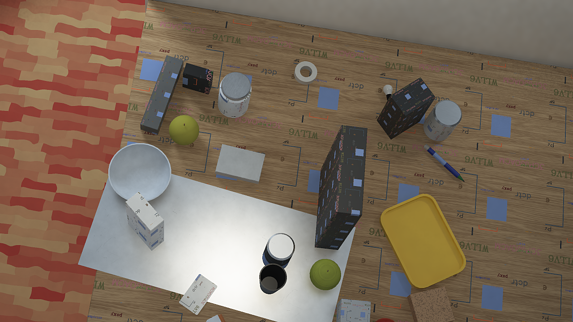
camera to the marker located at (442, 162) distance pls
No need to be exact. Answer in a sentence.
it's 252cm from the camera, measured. The distance from the camera to the marker located at (442, 162) is 252cm.
